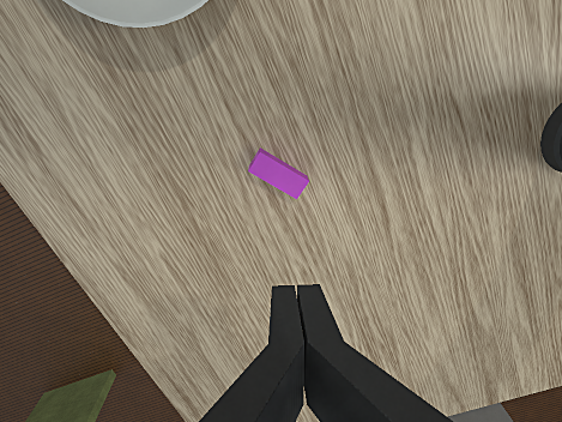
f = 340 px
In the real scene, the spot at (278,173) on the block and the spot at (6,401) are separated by 200.3 cm, point to point.
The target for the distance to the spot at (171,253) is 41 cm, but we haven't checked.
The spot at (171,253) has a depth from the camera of 39.6 cm.
